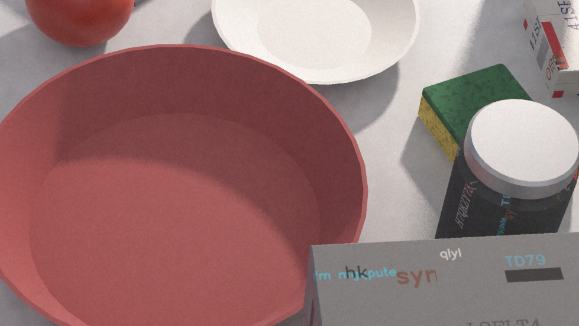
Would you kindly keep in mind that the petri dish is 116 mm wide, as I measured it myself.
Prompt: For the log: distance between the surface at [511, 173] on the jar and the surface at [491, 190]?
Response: 17 mm.

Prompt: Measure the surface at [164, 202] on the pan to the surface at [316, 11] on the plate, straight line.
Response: 214 mm.

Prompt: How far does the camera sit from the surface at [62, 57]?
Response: 823 mm.

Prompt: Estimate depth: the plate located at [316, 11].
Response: 862 mm.

